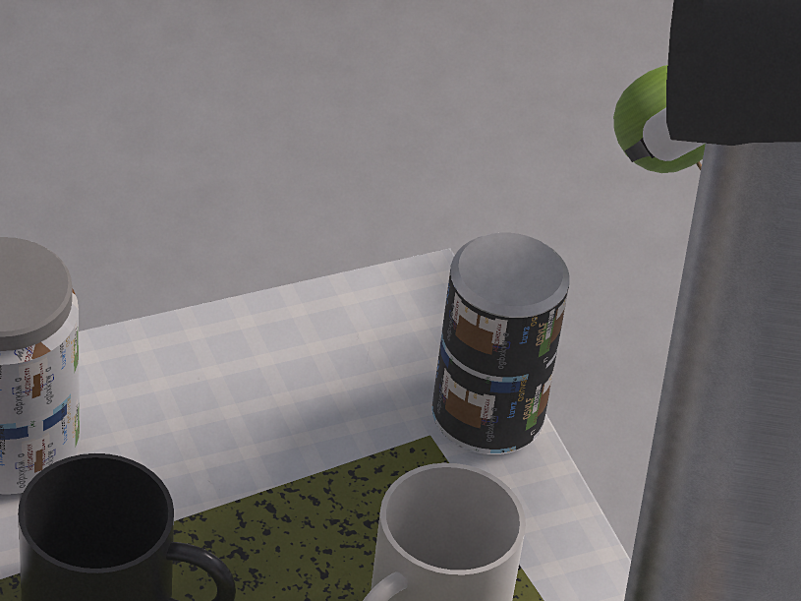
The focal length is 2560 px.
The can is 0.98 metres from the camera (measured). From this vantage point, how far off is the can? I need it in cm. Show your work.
Depth ≈ 98.0 cm (your figure)
No estimate is needed, so the answer is 98.0 cm.
